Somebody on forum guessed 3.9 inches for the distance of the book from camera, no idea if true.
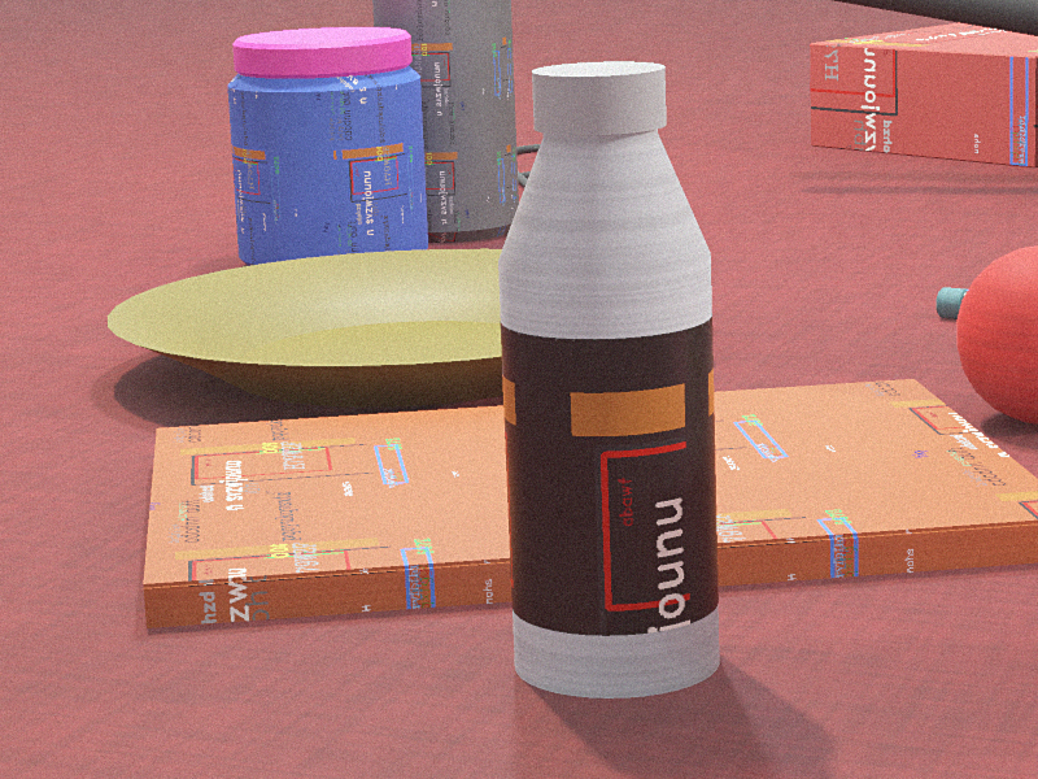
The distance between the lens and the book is 27.3 inches.
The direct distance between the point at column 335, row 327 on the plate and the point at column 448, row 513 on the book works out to 11.8 inches.
